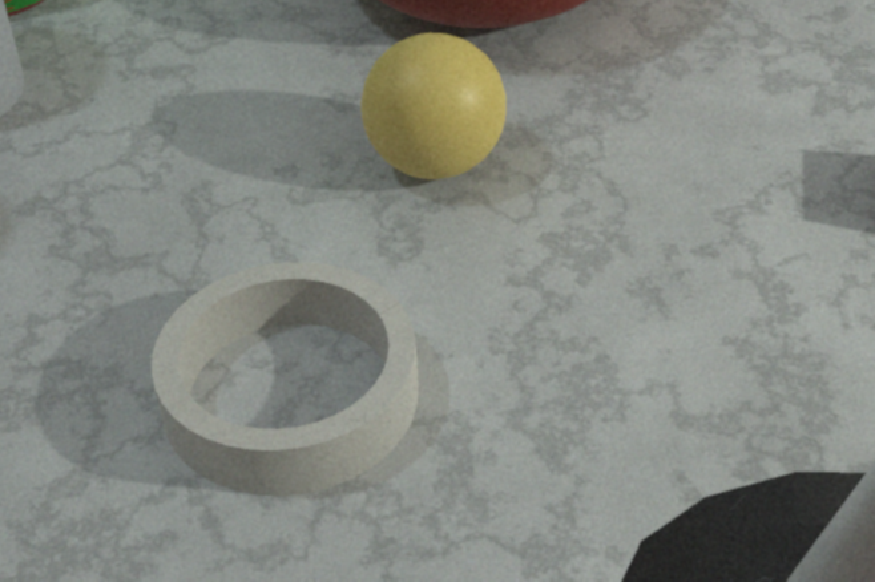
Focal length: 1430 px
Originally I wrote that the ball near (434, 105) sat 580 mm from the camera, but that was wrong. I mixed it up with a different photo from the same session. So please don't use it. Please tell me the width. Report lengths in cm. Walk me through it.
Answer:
Depth ≈ 60.0 cm
Endpoints: (361, 106), (504, 106)
Apparent size = 504 − 361 = 143 px
Physical size = depth × apparent size ÷ focal length = 60.0 × 143 ÷ 1430 = 6.0 cm
